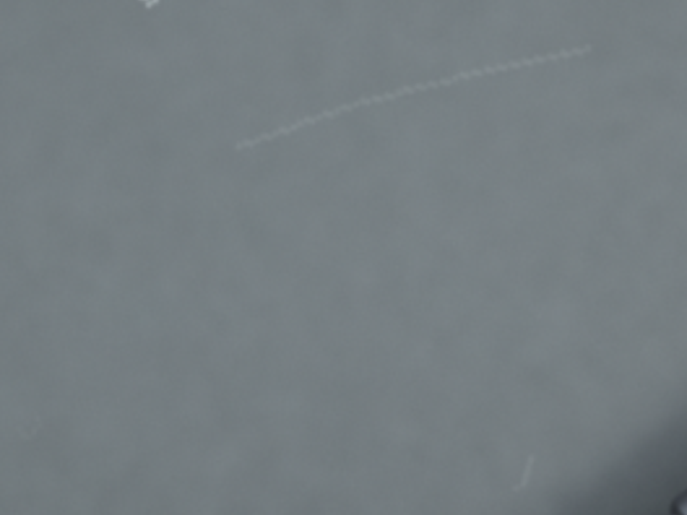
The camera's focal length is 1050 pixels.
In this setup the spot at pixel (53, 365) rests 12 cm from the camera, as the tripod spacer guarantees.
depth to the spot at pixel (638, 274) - 11.4 cm
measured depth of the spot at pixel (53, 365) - 12 cm
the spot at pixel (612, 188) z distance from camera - 11.5 cm
